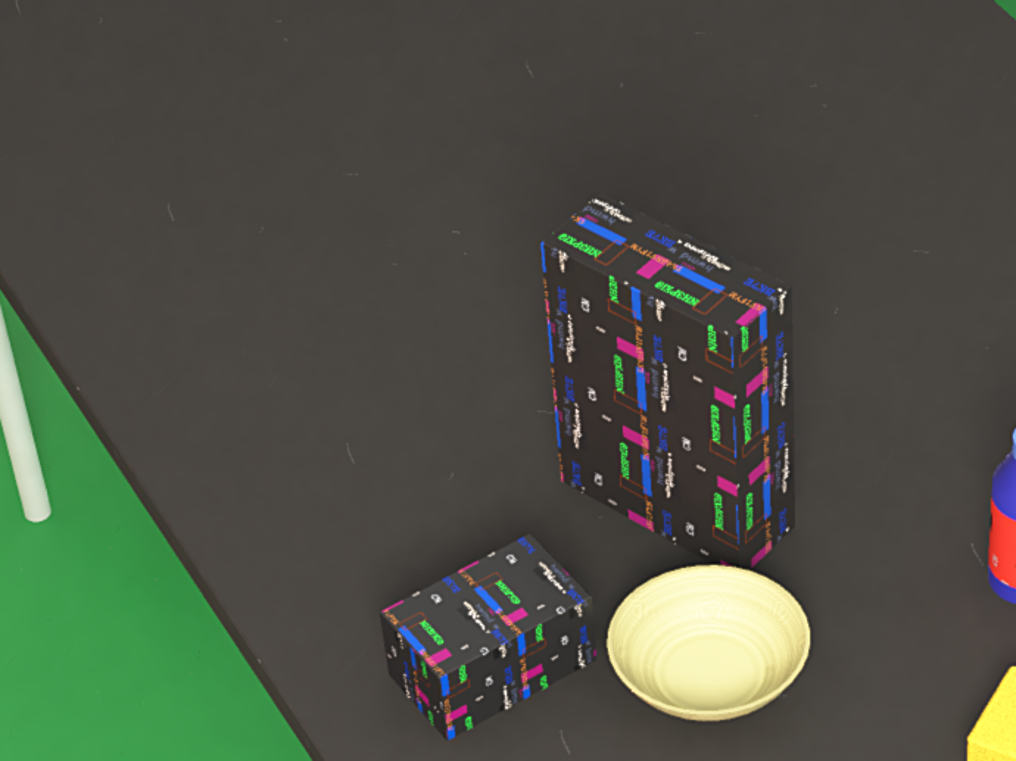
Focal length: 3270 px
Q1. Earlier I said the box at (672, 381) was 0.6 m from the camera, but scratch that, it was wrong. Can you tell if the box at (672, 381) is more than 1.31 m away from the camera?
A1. Yes

